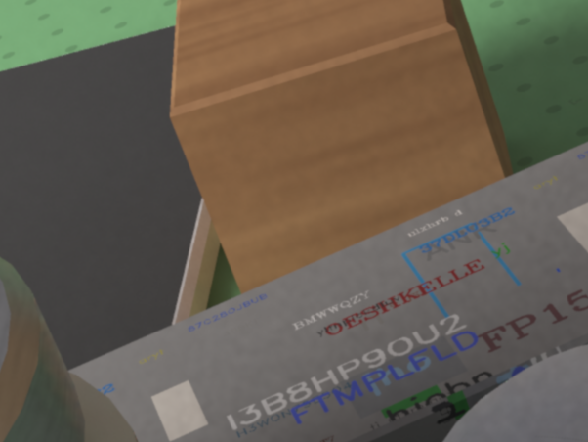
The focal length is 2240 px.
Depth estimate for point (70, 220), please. about 16.3 inches
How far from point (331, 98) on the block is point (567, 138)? about 2.6 inches
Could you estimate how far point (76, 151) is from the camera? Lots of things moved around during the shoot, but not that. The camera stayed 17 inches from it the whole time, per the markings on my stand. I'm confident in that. 17 inches
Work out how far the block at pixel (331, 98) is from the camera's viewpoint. about 13.5 inches
